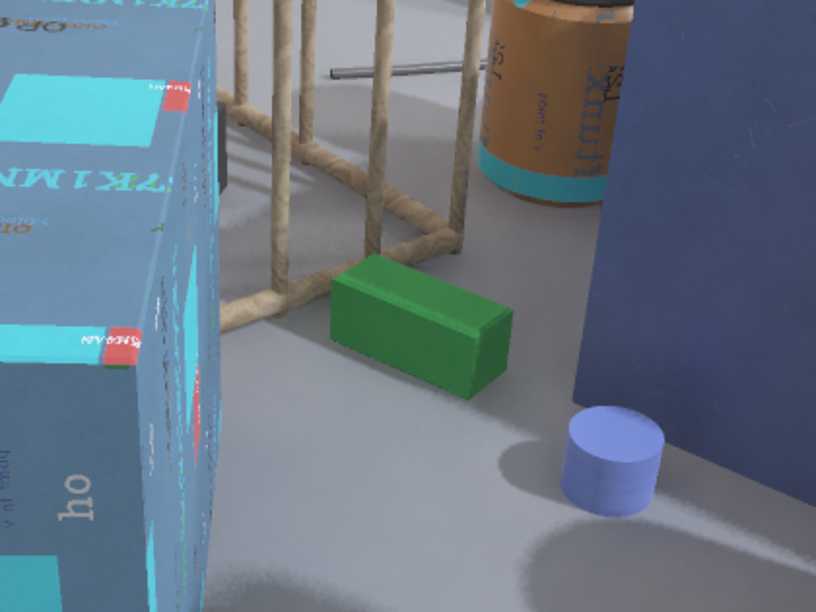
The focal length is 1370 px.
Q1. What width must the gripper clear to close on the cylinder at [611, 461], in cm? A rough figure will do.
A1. About 3 cm.

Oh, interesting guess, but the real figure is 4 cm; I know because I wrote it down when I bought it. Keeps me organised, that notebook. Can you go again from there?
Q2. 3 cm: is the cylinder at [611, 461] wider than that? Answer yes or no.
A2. yes

